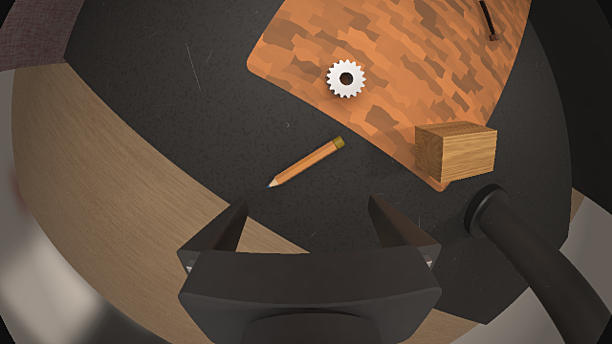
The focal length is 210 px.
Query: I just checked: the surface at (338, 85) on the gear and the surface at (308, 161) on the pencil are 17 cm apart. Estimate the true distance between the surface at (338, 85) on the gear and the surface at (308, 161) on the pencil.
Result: 17 cm
